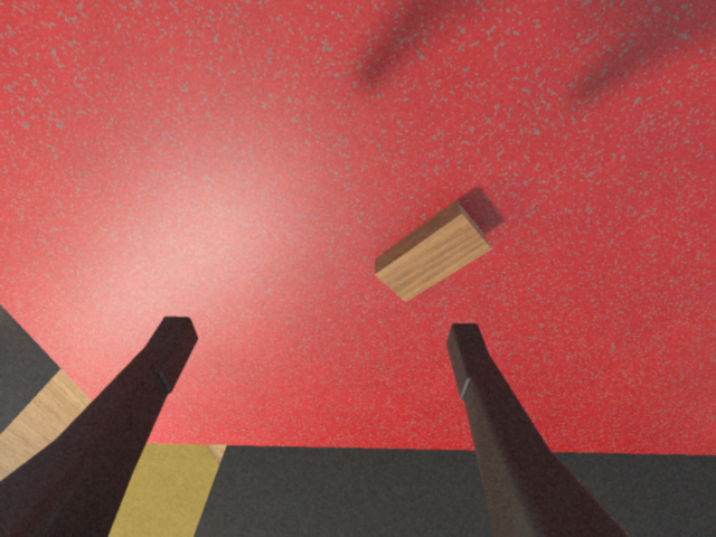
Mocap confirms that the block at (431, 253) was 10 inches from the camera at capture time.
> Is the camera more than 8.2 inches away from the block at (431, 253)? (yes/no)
yes
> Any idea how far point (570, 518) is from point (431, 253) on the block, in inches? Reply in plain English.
Straight line: 7.3 inches.
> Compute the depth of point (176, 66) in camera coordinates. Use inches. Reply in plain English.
That's 8.2 inches.
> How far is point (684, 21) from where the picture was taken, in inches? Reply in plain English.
The depth is 7.2 inches.
